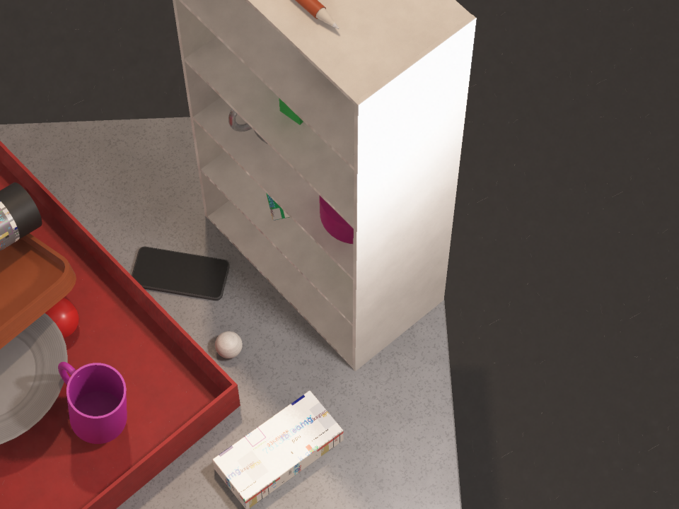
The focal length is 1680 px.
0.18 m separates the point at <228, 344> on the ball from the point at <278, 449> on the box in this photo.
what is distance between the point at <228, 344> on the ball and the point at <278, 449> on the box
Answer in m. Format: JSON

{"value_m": 0.18}

